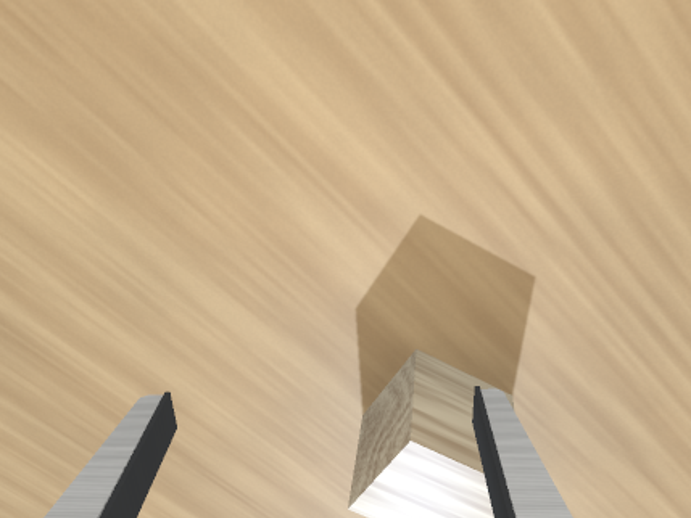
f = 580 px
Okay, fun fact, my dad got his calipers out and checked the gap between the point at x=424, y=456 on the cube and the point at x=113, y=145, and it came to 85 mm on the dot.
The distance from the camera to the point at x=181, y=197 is 119 mm.
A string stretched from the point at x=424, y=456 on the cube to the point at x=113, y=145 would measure 85 mm.
